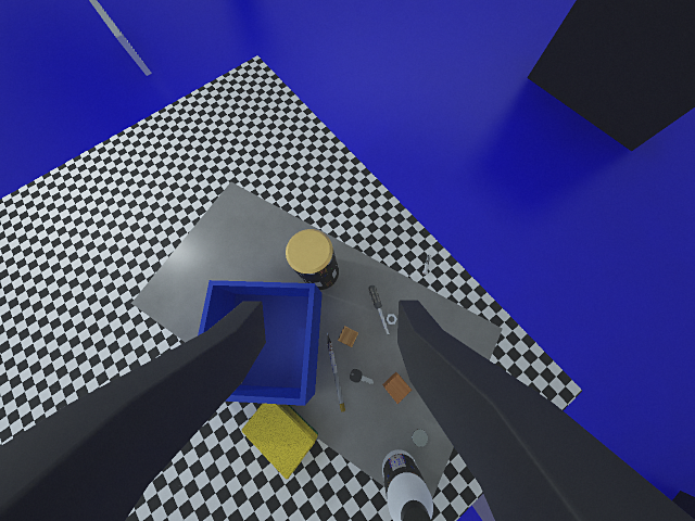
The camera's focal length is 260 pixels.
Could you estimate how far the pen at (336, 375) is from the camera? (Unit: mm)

~411 millimetres.

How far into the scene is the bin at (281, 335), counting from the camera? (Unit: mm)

~437 millimetres.

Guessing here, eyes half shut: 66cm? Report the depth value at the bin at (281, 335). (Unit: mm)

~437 millimetres.

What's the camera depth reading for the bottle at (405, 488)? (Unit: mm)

~293 millimetres.

